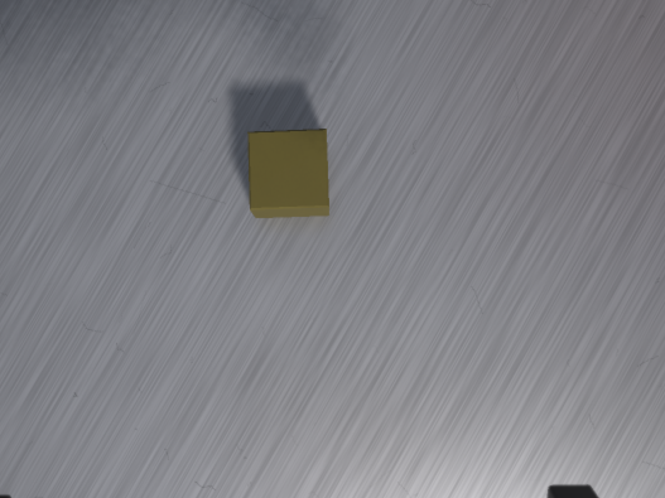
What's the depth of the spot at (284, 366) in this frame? 11.5 inches
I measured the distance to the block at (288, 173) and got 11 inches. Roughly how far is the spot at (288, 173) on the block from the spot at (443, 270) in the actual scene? 2.7 inches
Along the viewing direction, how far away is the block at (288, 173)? 11 inches
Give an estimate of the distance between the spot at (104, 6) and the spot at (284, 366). 5.8 inches
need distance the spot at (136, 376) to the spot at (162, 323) 0.8 inches
